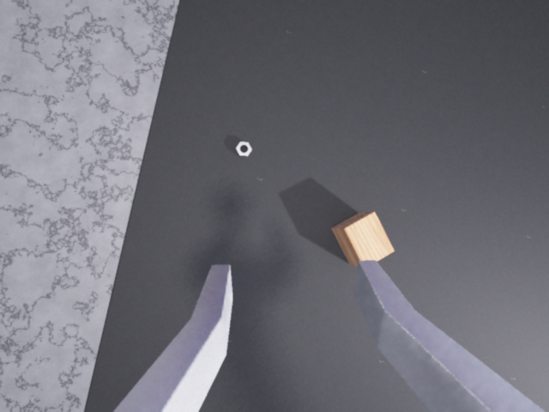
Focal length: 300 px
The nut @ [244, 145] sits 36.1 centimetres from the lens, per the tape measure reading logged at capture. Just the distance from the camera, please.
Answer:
36.1 centimetres
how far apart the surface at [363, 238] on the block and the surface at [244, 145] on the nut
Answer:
17.7 centimetres
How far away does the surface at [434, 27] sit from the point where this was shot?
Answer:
41.8 centimetres
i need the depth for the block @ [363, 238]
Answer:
33.8 centimetres
